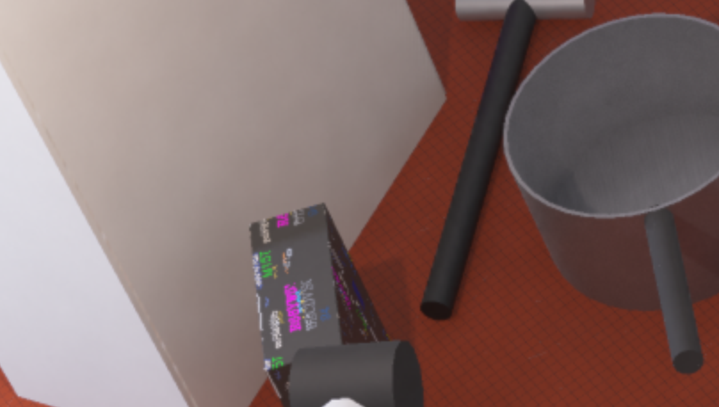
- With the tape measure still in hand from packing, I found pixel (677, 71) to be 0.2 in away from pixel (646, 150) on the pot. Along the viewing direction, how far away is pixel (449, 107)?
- 11 feet
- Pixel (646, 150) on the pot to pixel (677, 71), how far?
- It looks closer to 0.2 feet, so I'd double-check that 0.2 in.
